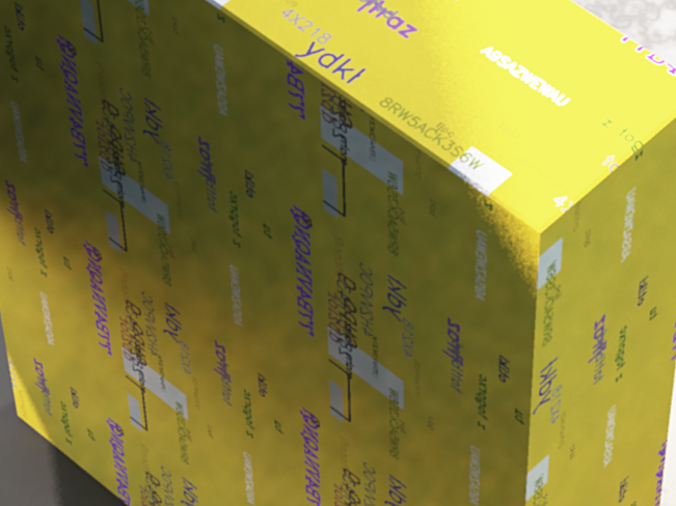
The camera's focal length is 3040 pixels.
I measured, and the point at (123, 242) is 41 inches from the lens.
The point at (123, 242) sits 41 inches from the camera.
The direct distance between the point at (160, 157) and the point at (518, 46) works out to 6 inches.
